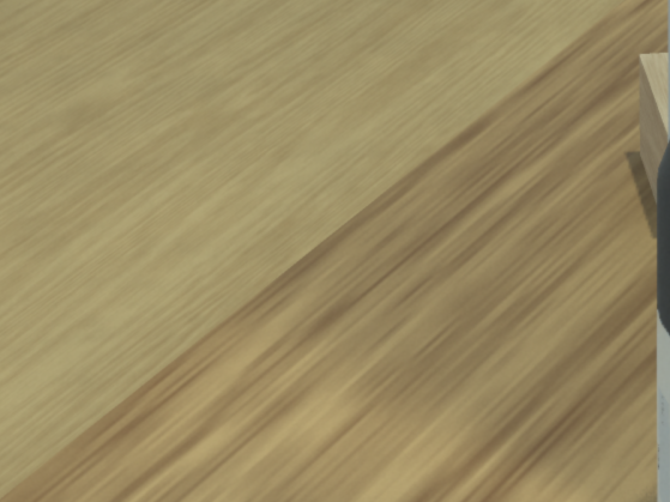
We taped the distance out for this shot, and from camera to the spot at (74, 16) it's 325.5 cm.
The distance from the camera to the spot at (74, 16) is 325.5 cm.
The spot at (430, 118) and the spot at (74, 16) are 50.6 cm apart.
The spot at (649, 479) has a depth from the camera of 83.4 cm.
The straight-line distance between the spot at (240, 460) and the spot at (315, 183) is 197.8 cm.
